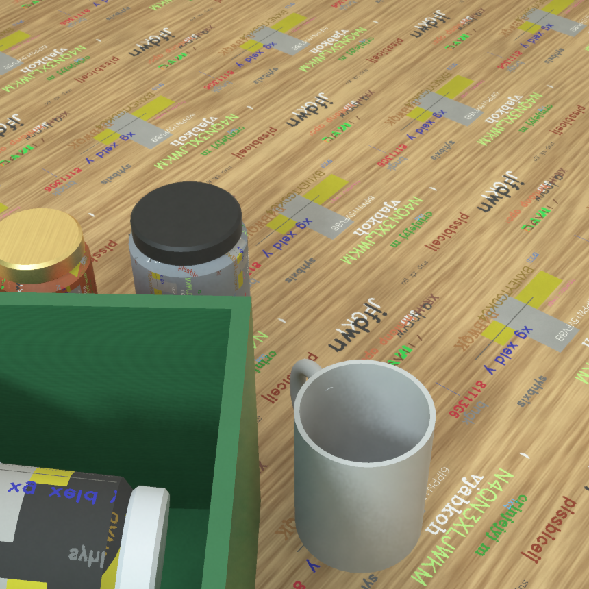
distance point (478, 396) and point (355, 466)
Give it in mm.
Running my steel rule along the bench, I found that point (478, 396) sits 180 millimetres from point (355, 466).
180
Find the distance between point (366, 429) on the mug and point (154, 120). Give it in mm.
408
